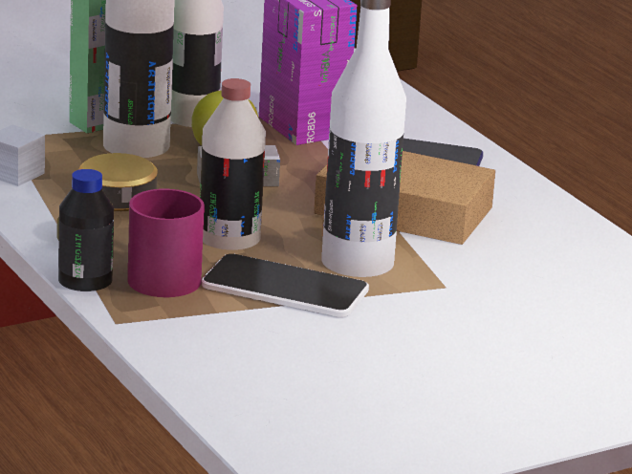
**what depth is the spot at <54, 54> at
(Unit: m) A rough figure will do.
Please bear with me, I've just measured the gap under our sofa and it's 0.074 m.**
3.1

